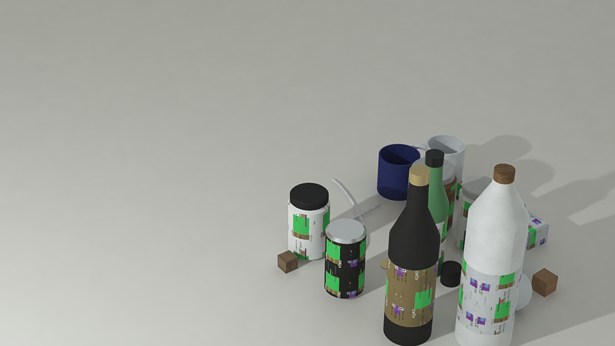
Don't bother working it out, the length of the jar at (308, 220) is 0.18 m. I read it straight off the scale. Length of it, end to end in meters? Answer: 0.18 m, as you mentioned.
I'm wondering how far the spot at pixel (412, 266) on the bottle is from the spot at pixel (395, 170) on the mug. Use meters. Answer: 0.55 m
